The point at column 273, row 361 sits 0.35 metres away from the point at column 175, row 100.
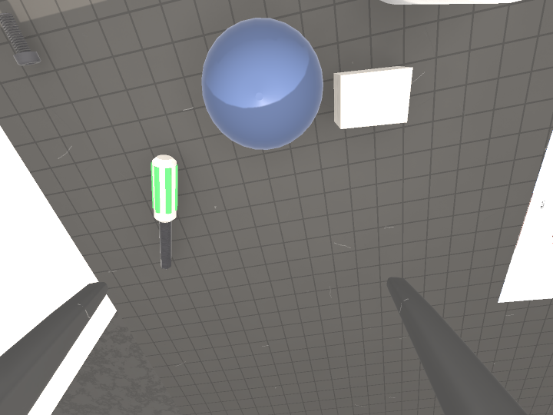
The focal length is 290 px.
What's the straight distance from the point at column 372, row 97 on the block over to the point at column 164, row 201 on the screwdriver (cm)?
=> It comes to 19.4 cm.
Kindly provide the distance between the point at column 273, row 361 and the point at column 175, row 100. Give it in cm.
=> I get 35 cm.
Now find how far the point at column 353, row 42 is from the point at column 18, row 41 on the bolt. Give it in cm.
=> Straight line: 24.9 cm.
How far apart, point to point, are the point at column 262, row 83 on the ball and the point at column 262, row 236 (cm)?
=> Straight line: 17.4 cm.
